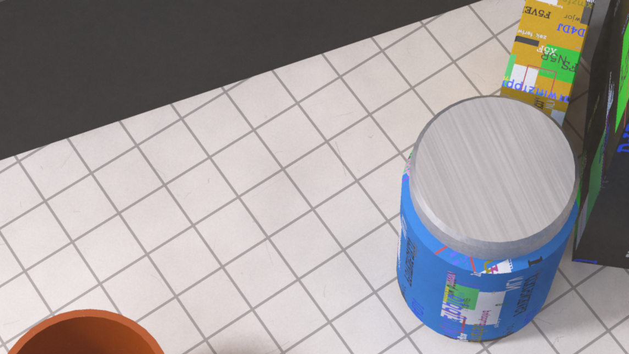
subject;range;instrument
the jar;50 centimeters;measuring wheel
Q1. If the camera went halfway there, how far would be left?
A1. 25 centimeters.

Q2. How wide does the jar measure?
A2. Roughly 6.6 centimeters.

